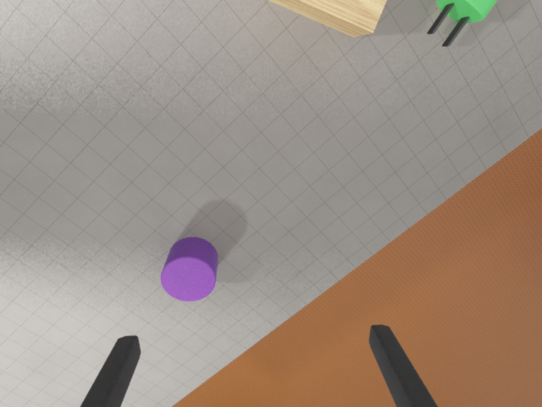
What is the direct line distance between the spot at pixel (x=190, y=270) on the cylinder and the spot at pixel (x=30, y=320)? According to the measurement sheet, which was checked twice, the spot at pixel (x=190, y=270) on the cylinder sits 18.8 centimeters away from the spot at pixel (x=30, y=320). 18.8 centimeters
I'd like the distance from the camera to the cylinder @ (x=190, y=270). 27.3 centimeters
